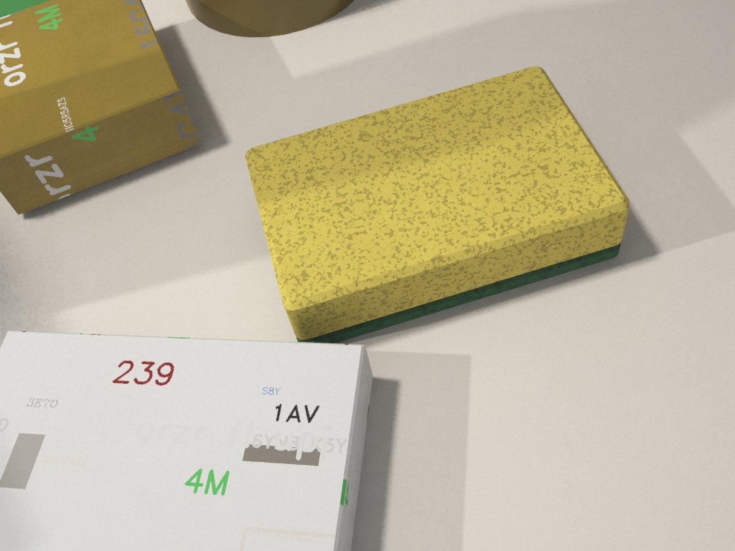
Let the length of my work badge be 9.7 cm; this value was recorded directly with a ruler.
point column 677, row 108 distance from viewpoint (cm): 28.9
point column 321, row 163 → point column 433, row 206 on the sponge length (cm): 4.3
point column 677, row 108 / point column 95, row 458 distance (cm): 23.4
